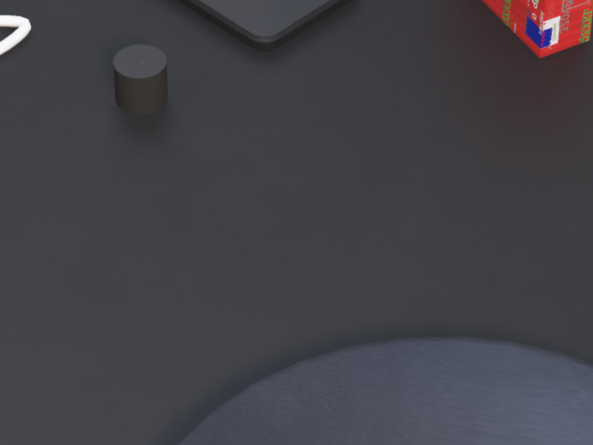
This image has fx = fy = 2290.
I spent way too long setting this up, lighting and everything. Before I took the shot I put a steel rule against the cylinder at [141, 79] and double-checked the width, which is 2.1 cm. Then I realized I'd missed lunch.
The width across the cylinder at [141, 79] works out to 2.1 cm.
